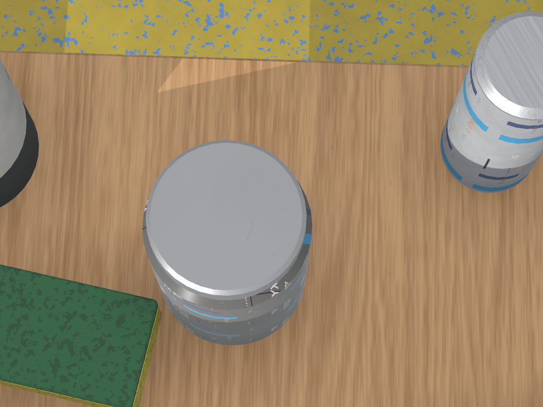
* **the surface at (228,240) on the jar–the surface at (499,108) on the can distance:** 13.8 cm.
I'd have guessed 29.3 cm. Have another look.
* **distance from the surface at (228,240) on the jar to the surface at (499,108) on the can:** 13.8 cm.
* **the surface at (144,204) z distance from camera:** 72.8 cm.
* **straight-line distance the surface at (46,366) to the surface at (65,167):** 12 cm.
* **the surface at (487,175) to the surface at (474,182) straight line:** 1.8 cm.
